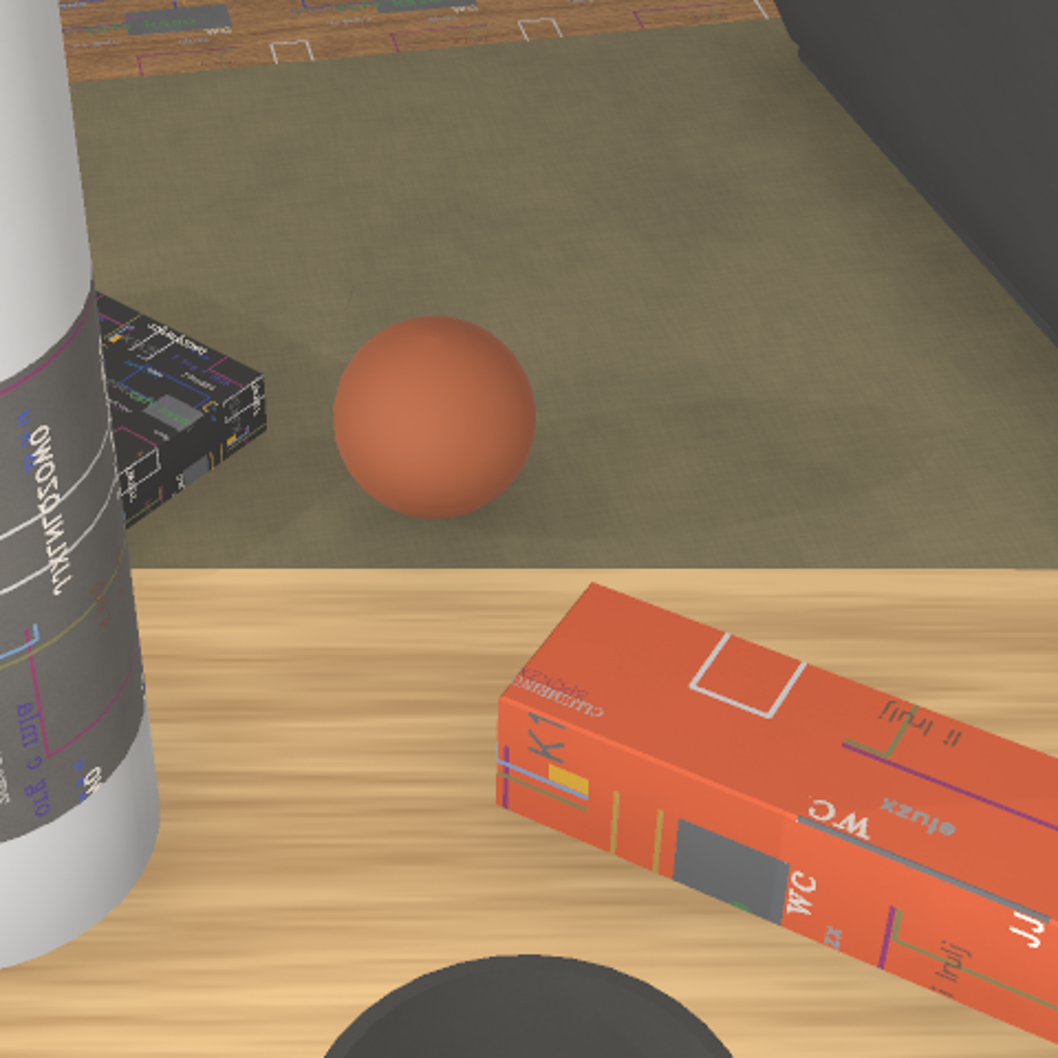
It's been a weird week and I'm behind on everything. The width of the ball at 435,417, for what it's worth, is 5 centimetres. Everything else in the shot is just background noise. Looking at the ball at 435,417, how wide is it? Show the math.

True size: about 5.0 cm (from the question)
There's nothing to calculate: the width is 5.0 cm.
